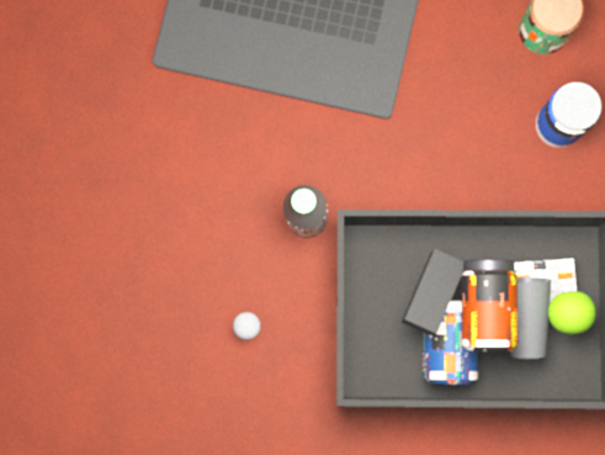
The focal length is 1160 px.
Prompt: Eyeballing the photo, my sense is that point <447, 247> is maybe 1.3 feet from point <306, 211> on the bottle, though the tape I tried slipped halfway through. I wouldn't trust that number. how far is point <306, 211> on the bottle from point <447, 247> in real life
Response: It comes to 0.9 feet.

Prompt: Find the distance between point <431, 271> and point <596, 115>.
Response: 1 foot or so.

